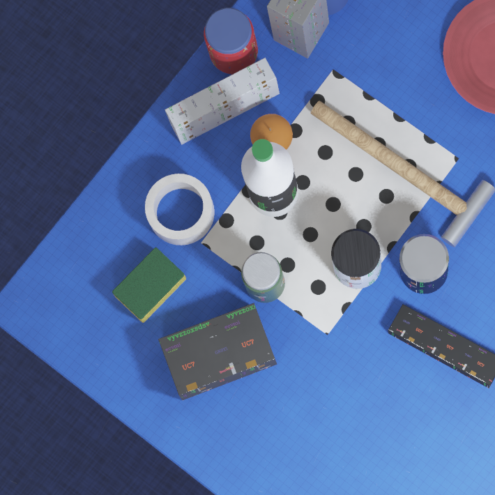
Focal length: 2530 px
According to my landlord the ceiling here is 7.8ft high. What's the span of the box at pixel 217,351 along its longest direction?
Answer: 0.5ft
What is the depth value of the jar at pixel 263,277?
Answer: 12.4ft
